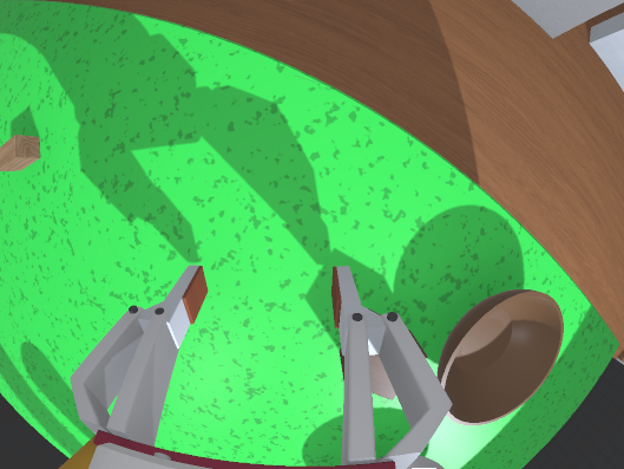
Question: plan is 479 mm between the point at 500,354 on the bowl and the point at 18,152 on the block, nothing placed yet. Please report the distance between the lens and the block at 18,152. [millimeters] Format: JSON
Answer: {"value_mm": 130}

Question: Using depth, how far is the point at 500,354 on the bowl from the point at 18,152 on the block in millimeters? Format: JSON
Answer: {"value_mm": 408}

